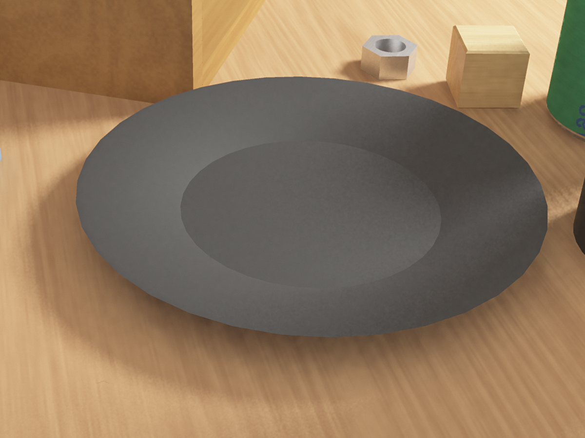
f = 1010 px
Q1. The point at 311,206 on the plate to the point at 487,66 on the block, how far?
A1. approx. 13.1 centimetres

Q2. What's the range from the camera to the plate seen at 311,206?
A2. approx. 42 centimetres

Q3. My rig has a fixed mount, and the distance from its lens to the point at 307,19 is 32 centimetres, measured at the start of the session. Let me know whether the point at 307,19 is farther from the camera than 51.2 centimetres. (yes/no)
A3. no

